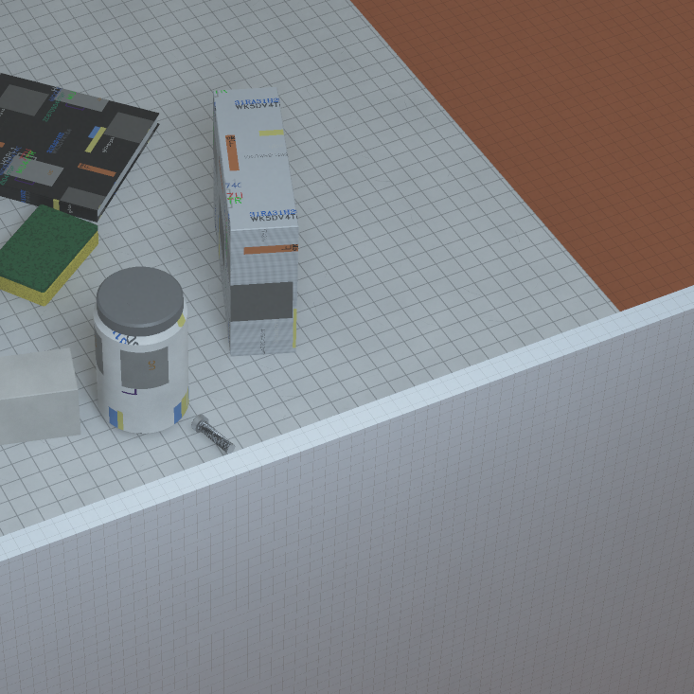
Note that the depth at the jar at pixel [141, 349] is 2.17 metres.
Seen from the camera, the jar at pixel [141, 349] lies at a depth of 2.17 metres.
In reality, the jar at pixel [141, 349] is 0.08 metres wide.
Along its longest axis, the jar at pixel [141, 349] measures 0.15 metres.
